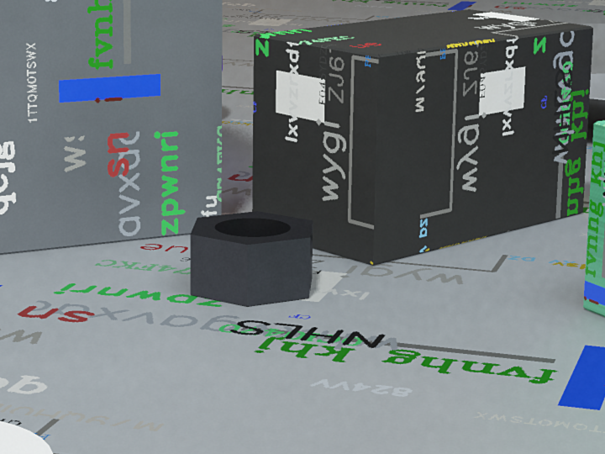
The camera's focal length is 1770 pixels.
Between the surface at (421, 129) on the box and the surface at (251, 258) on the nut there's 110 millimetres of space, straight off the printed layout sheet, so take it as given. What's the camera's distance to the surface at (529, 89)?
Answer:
785 millimetres
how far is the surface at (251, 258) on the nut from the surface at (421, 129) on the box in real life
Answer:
110 millimetres
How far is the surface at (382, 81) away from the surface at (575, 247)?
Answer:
122 millimetres
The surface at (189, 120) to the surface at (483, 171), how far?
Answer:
130 millimetres
